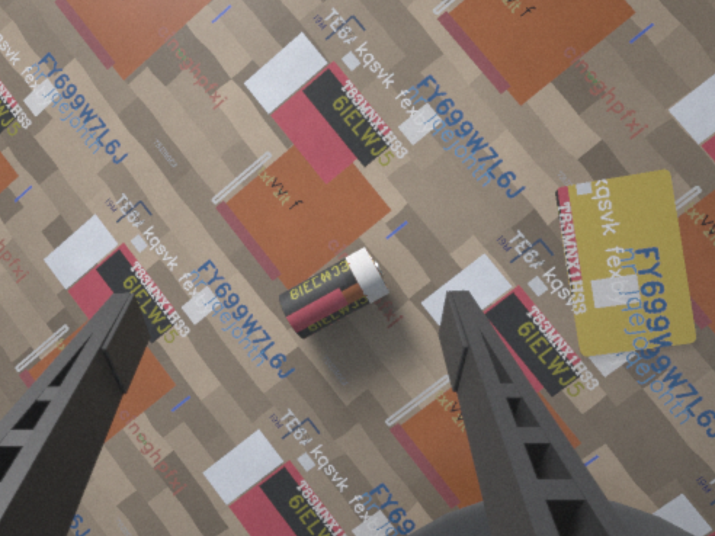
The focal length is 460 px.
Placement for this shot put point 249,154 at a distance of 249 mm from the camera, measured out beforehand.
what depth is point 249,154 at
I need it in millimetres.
249 millimeters.
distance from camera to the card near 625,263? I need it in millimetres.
235 millimeters.
